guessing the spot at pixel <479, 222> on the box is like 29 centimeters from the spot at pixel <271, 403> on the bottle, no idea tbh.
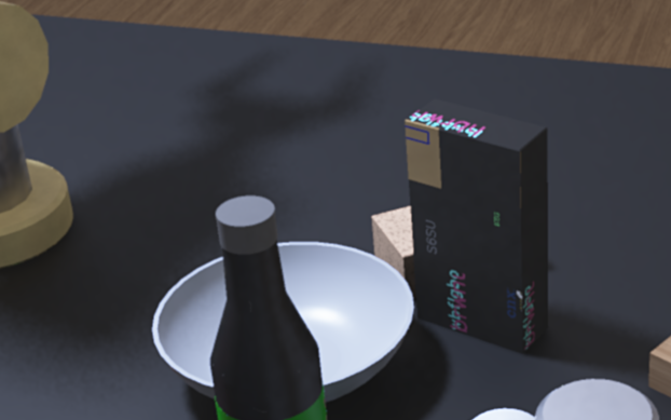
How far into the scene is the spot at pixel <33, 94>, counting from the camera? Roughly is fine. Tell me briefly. It's 113 centimeters away.
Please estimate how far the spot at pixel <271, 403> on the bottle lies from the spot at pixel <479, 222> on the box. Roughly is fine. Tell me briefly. It comes to 25 centimeters.
